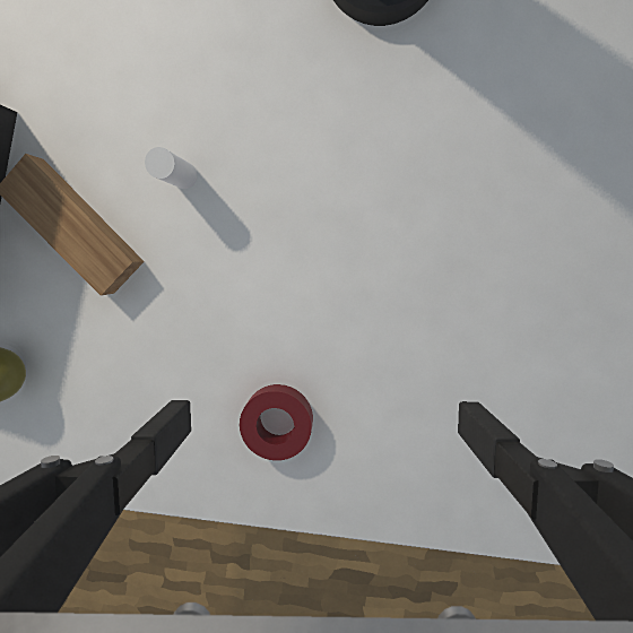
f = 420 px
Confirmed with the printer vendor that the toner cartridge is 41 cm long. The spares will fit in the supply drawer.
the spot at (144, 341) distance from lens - 36 cm
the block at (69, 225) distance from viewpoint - 33 cm
